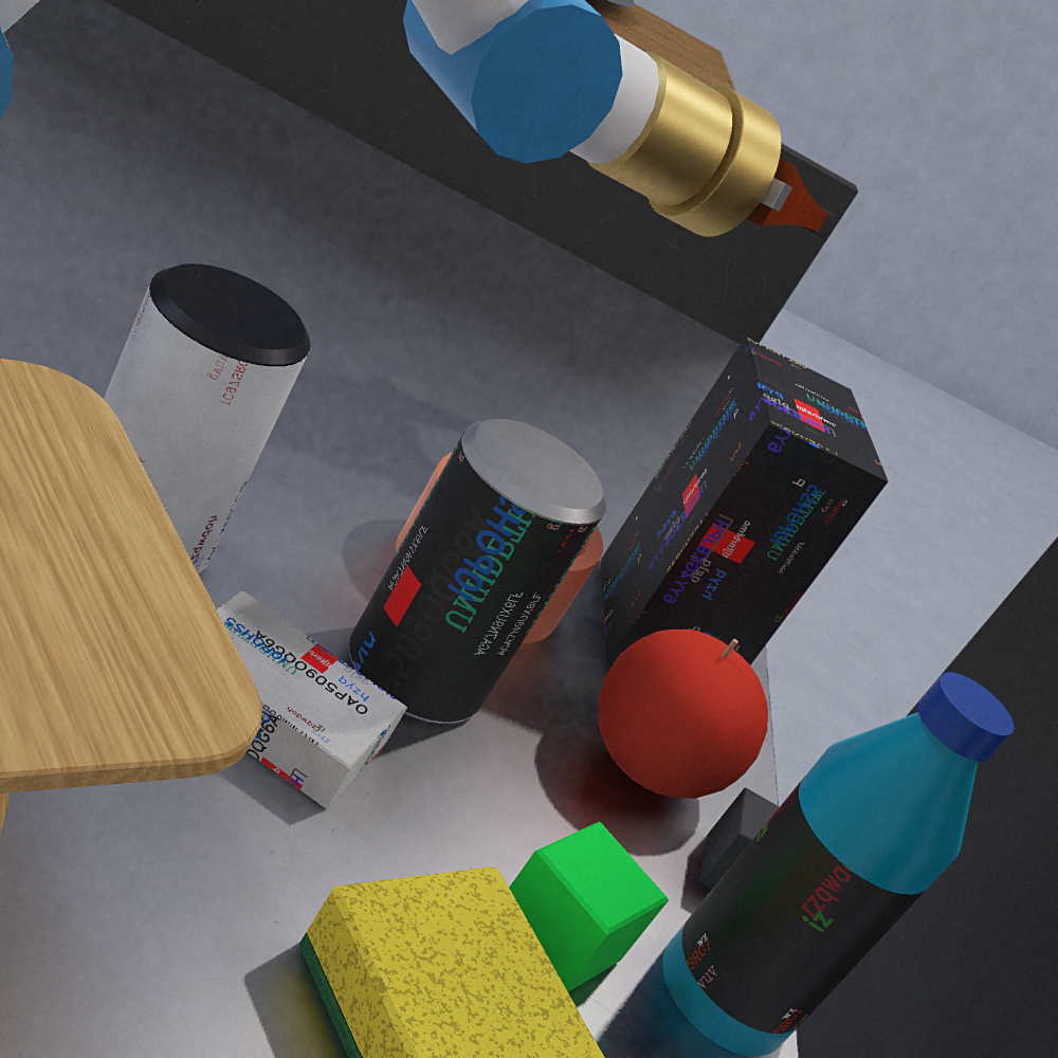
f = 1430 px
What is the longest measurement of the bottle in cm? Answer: roughly 17.1 cm
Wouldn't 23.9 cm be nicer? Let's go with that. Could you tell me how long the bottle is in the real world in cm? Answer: roughly 17.1 cm
